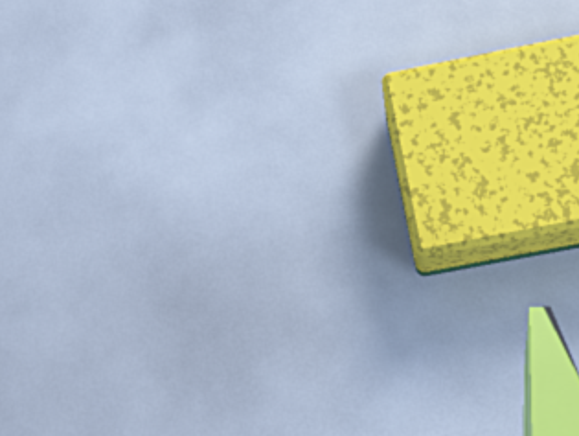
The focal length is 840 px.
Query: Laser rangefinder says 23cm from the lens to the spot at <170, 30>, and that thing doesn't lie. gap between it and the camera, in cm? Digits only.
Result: 23
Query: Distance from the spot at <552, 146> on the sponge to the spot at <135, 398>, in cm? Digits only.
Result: 11.3
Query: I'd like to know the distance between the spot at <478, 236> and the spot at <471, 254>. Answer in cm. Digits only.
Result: 0.8
